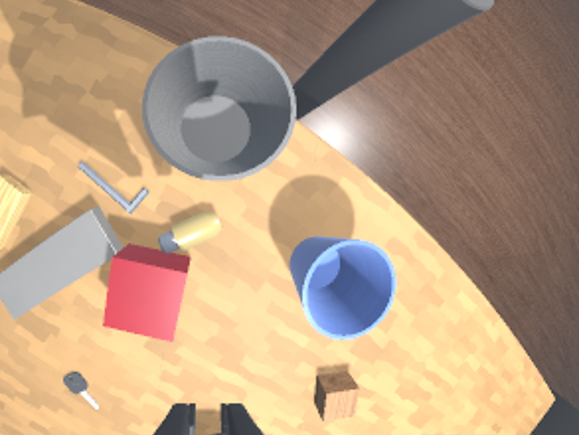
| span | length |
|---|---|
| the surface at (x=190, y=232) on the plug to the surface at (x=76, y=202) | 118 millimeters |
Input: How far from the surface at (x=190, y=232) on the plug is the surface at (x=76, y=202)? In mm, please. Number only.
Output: 118
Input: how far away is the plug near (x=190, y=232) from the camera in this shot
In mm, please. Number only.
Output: 279
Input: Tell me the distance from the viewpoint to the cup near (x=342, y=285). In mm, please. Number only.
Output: 320
